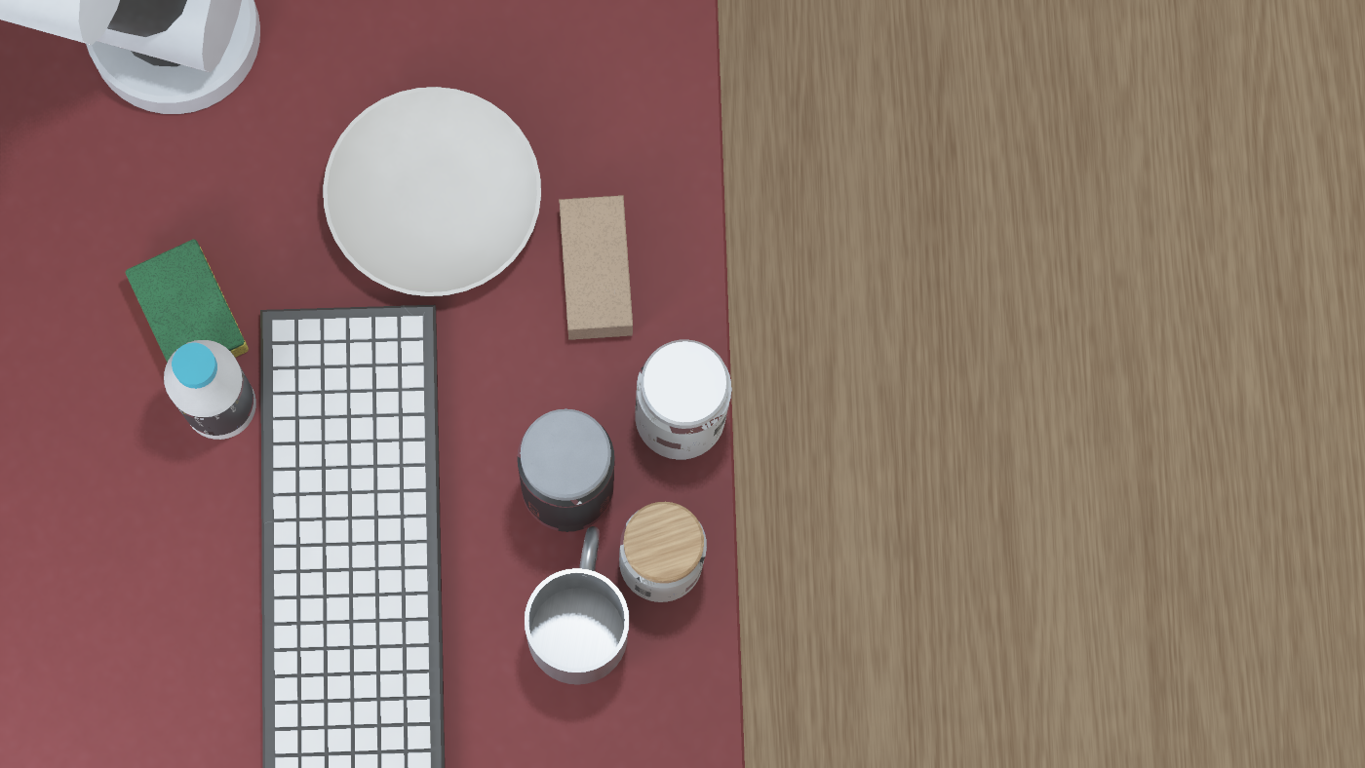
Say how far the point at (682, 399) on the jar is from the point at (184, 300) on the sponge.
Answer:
~0.39 m
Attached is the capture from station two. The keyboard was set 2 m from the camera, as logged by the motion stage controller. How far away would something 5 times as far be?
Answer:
Going by the figure you gave, it's 10 m.
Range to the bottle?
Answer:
It's 1.92 m away.
